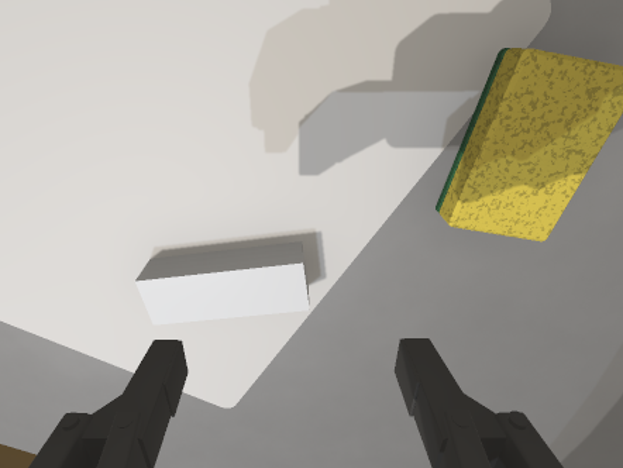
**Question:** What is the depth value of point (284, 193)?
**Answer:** 223 millimetres

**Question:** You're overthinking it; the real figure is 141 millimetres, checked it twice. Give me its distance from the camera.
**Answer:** 141 millimetres

